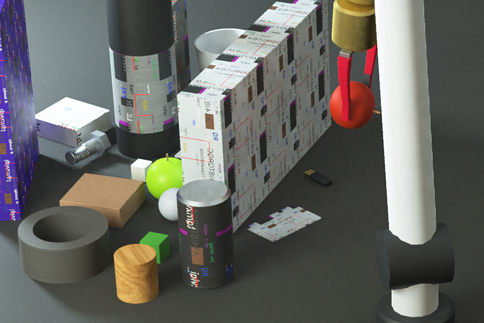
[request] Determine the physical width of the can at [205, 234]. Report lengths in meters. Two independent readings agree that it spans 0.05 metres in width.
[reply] 0.05 metres
